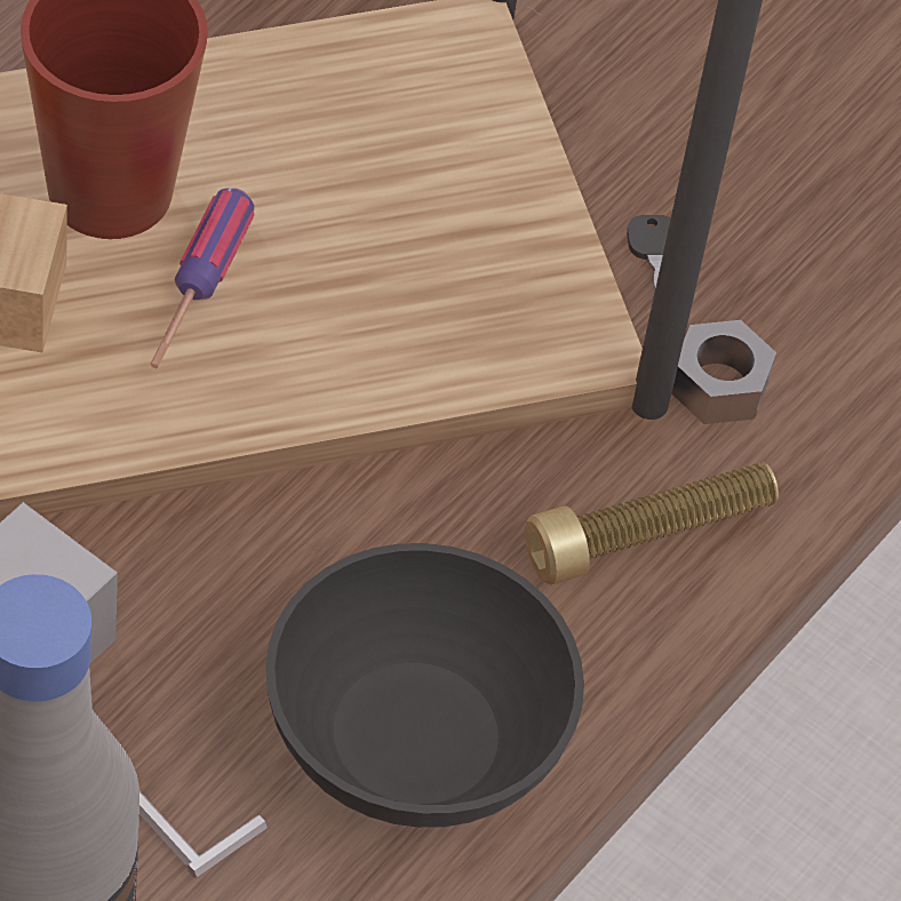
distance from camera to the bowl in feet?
4

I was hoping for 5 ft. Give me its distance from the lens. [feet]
4

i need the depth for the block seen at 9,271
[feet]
4

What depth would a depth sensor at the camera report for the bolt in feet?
4

